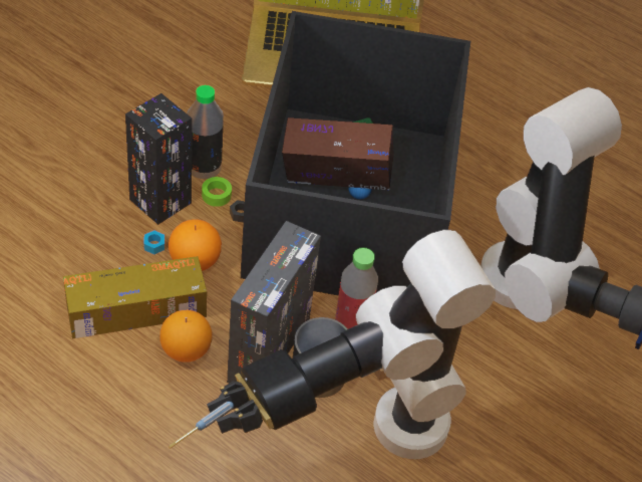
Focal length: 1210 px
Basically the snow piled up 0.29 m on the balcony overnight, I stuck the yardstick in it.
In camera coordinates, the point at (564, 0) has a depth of 2.44 m.
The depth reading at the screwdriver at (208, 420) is 1.51 m.
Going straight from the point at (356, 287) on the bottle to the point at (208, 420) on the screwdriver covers 0.36 m.
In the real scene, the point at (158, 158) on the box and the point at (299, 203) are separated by 0.25 m, point to point.
